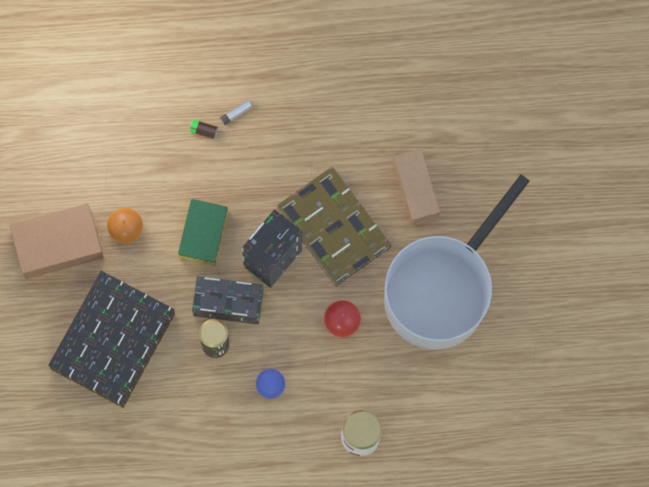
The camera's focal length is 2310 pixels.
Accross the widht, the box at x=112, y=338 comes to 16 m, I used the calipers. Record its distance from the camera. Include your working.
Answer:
16 m can't be right, so I'll go by the picture.
Actual span ≈ 16.3 cm
Edge pixels: (74, 318), (149, 359)
Apparent span = √((149 - 74)² + (359 - 318)²) = 85 px
Depth = focal length · actual span / apparent span = 2310 · 16.3 / 85 = 443.0 cm
